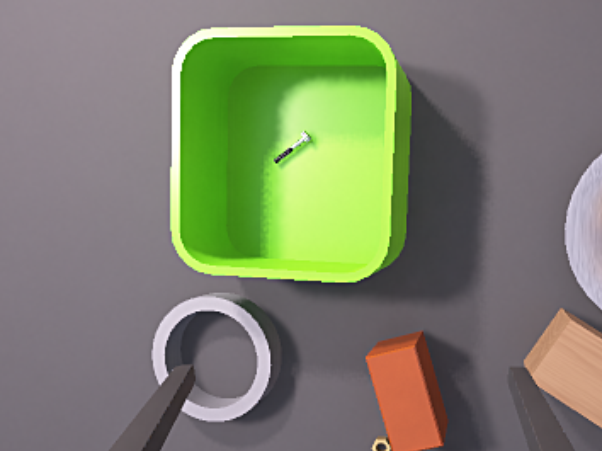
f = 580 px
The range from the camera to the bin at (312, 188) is 0.44 m.
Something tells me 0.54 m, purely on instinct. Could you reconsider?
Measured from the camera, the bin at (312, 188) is 0.44 m away.
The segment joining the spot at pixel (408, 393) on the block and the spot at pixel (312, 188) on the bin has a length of 0.17 m.
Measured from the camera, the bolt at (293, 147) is 0.44 m away.
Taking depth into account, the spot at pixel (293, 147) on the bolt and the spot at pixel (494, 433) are 0.26 m apart.
